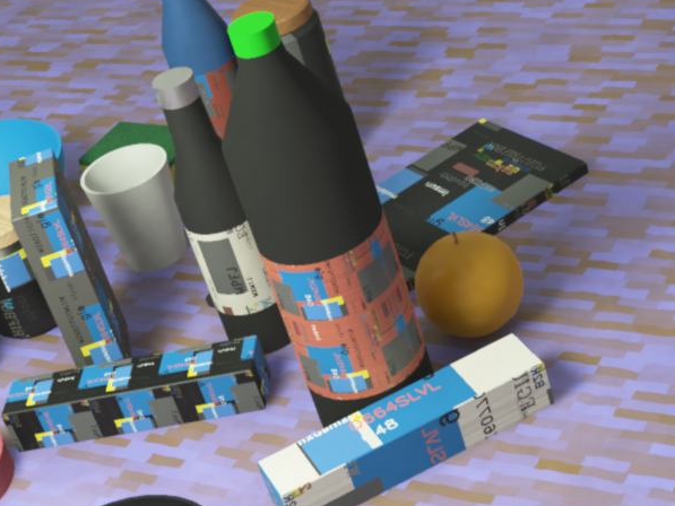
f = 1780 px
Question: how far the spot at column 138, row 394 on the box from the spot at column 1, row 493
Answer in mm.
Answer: 123 mm

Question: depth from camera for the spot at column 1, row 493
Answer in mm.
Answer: 1303 mm

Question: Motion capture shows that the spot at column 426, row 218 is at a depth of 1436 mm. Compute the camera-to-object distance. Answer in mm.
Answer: 1436 mm

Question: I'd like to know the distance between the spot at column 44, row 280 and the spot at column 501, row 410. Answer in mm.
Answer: 353 mm

